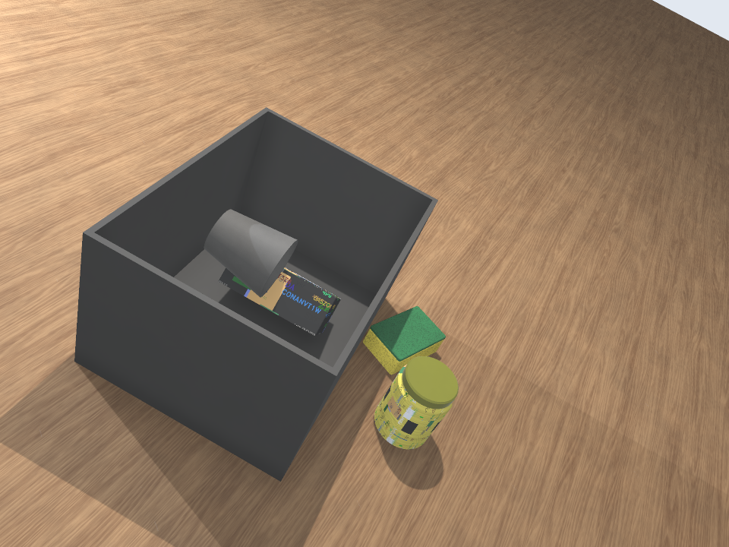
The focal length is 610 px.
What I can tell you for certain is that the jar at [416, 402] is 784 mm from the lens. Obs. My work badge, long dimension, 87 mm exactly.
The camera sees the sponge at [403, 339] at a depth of 942 mm.
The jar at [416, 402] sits 784 mm from the camera.
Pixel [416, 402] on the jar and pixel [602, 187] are 1174 mm apart.
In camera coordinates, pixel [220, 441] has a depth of 748 mm.
